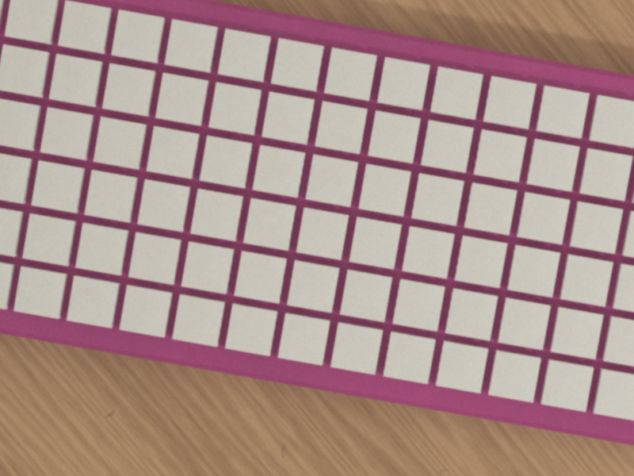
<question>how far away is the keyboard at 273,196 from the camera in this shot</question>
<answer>Estimated at 49.4 centimeters.</answer>
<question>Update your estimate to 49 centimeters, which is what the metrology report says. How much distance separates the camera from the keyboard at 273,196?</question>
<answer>Depth: 49 centimeters.</answer>
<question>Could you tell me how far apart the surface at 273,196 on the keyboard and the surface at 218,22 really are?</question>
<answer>6.4 centimeters</answer>
